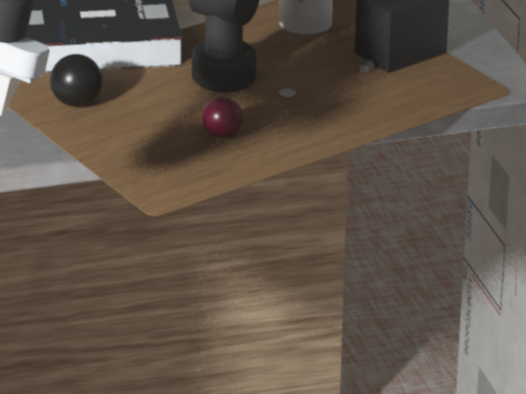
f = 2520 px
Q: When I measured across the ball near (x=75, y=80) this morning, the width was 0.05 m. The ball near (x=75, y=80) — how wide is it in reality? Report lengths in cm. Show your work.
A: Real size = 5.0 cm, as given
So the width is 5.0 cm.
